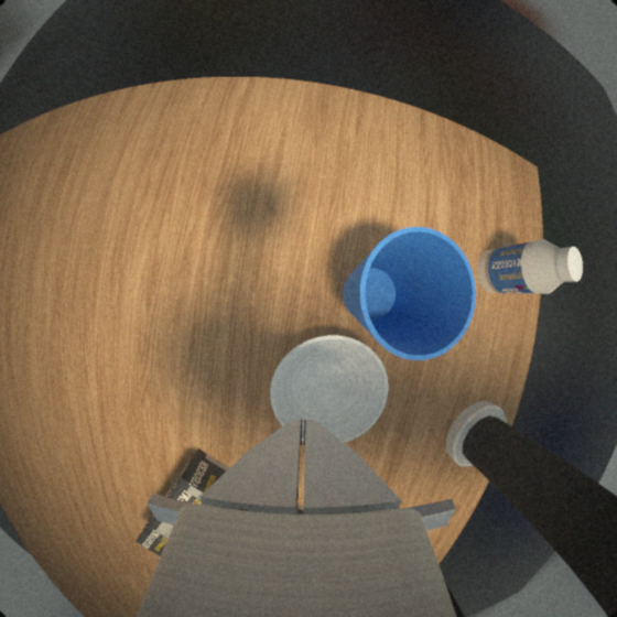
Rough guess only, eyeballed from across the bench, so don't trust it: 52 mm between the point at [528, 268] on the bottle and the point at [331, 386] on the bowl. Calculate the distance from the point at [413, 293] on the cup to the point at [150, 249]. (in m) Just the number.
0.266
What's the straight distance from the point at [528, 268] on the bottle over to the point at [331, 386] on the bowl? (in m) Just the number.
0.225
